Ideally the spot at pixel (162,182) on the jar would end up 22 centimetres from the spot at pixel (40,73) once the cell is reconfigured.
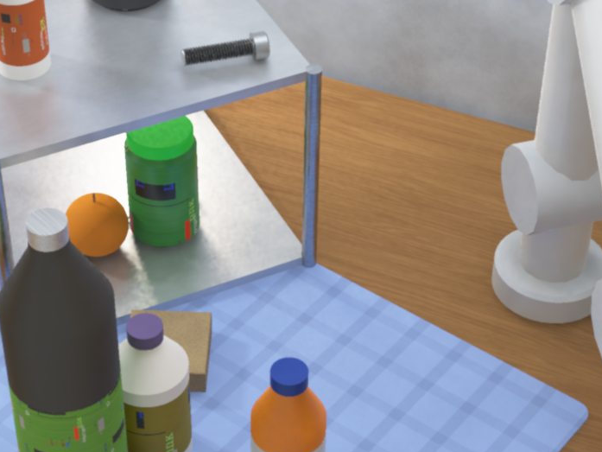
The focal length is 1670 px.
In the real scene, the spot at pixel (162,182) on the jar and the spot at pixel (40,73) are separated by 17 centimetres, point to point.
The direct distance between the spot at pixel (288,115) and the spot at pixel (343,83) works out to 8 centimetres.
